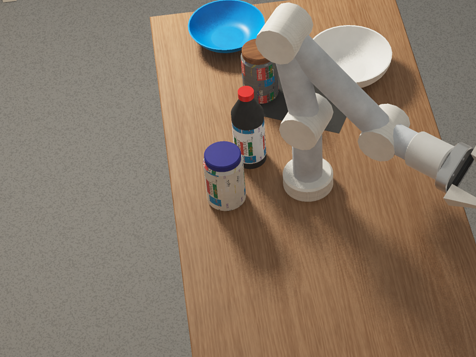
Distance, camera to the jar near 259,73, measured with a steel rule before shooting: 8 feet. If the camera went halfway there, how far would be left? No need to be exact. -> 4 feet.
